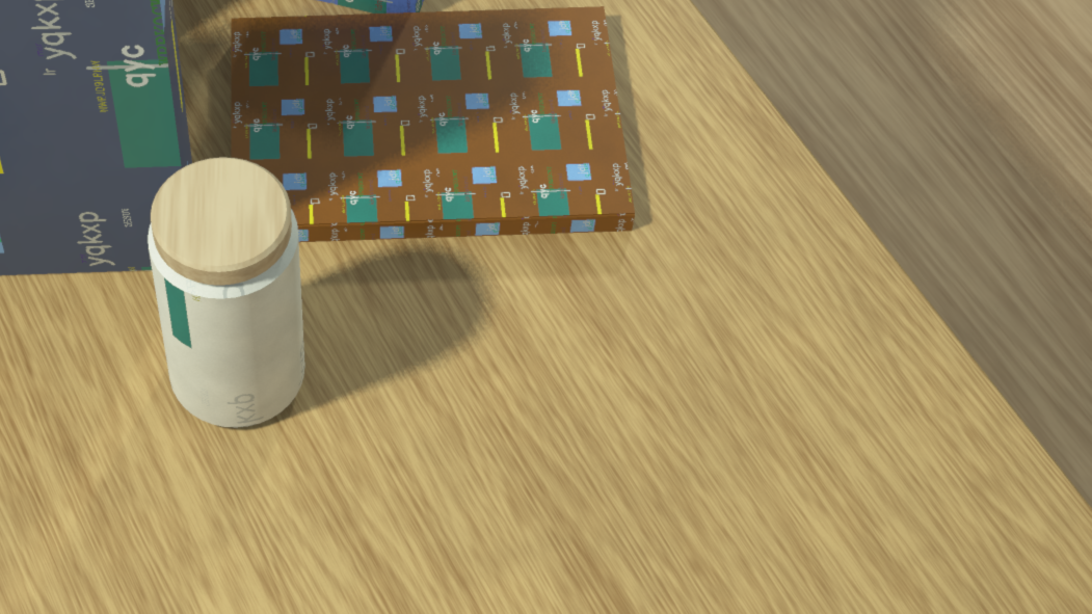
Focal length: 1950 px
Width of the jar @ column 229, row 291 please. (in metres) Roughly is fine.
Around 0.07 metres.

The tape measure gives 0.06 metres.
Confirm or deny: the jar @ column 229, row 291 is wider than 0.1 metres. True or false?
False.

